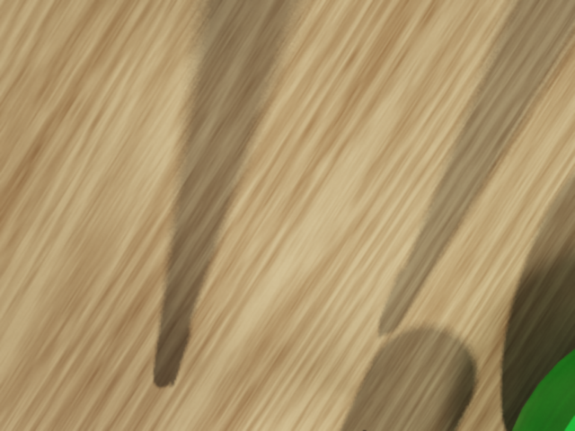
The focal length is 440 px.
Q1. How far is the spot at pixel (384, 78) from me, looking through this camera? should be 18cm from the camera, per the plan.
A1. 15.1cm

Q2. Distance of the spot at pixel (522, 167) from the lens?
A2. 16.2cm

